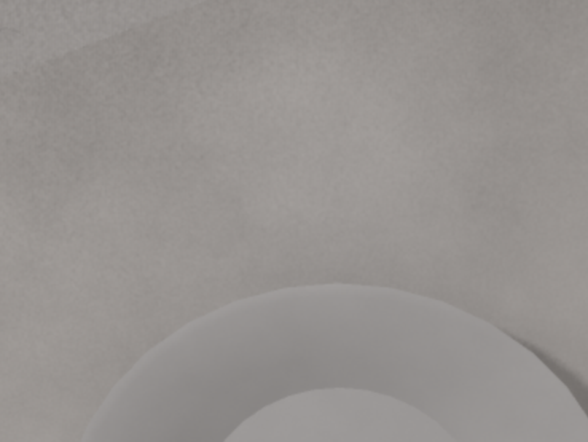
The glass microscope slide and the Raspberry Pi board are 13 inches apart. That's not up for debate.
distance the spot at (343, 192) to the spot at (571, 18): 2.8 inches.
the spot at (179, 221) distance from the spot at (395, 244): 2.2 inches.
